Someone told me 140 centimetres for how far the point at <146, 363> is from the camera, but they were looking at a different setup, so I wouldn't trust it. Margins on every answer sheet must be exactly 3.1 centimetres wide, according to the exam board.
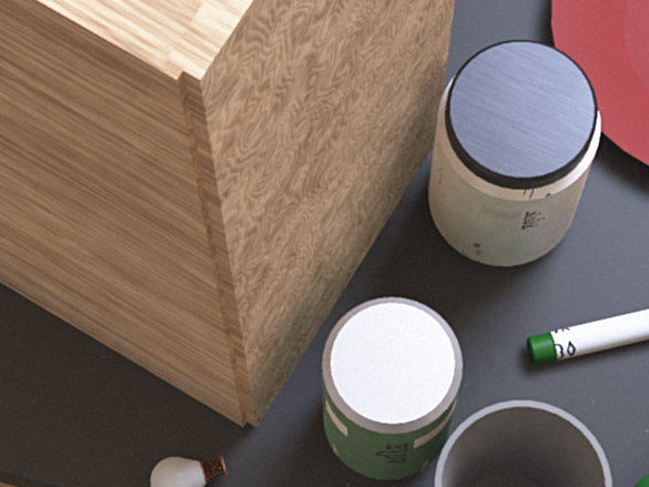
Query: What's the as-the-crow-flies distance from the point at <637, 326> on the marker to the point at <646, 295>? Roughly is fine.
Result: 3 centimetres.
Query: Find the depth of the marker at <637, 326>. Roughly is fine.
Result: 116 centimetres.
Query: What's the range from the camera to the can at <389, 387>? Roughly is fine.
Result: 104 centimetres.
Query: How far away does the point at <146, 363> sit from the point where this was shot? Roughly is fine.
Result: 115 centimetres.
